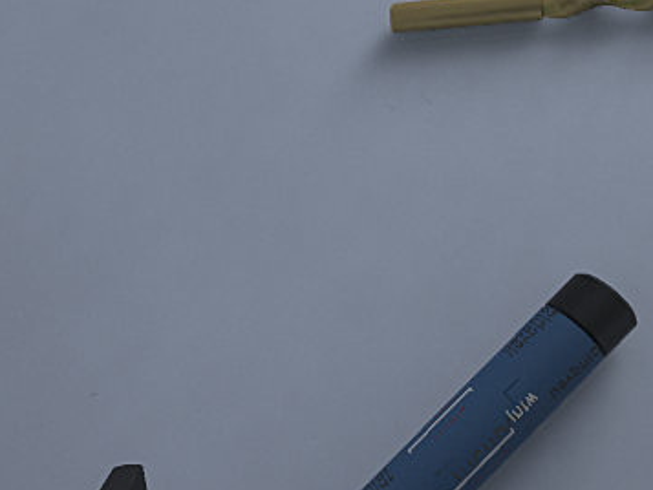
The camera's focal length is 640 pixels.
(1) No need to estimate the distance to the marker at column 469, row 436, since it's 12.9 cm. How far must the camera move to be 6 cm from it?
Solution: 6.9 cm
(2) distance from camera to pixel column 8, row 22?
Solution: 25.6 cm
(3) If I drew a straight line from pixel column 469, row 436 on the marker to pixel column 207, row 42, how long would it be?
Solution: 15.5 cm
